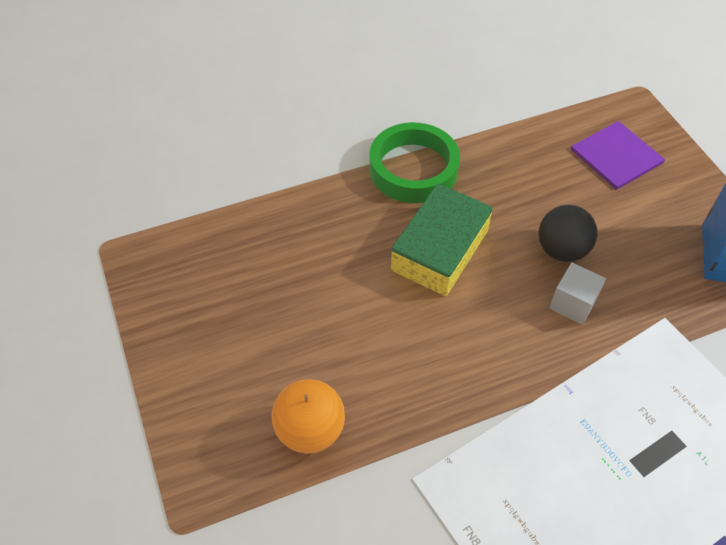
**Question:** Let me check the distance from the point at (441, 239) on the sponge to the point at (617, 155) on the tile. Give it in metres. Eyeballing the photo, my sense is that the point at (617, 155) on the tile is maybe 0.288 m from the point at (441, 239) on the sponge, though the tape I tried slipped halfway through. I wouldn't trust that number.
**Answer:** 0.255

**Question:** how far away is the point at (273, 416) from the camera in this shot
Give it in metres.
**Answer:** 0.648

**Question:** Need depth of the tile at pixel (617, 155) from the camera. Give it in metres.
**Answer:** 0.868

